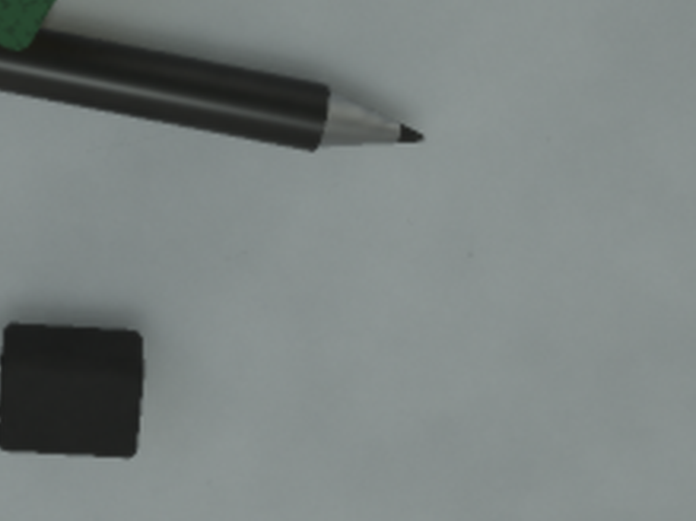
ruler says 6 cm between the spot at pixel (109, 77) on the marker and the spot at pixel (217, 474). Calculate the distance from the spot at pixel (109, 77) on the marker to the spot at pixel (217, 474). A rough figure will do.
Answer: 6 cm.
